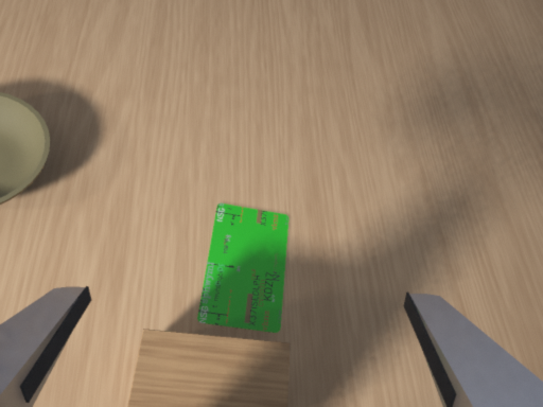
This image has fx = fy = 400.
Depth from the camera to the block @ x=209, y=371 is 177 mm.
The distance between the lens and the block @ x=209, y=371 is 177 mm.
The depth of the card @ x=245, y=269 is 253 mm.
